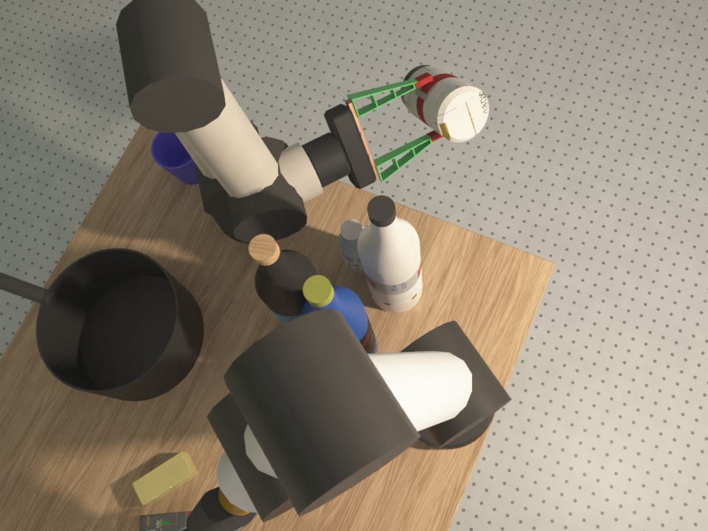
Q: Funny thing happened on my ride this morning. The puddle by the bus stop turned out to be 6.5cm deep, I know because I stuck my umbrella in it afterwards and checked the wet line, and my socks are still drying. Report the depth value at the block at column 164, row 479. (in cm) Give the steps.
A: True size ≈ 8.4 cm
Edges: (138, 496), (192, 461)
Size in the image = sqrt((192 - 138)^2 + (496 - 461)^2) = 64 px
Focal length ≈ 680 px
Depth = focal length * true size / size in the image = 680 * 8.4 / 64 = 89.2 cm
